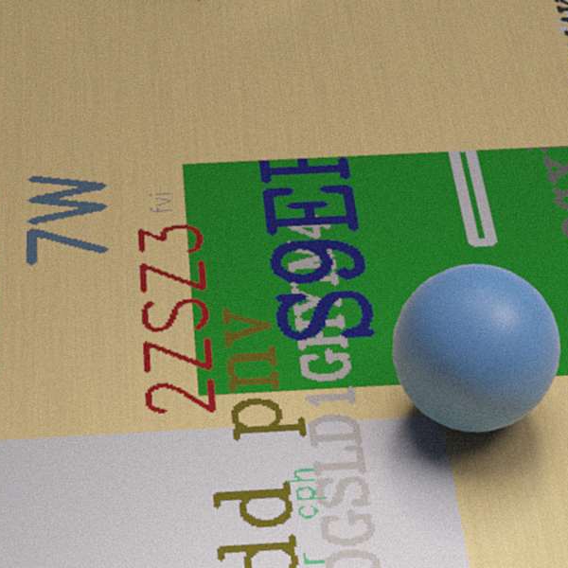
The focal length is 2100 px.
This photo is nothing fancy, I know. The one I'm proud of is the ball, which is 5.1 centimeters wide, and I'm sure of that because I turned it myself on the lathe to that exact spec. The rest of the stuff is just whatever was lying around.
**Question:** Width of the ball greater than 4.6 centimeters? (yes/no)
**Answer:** yes

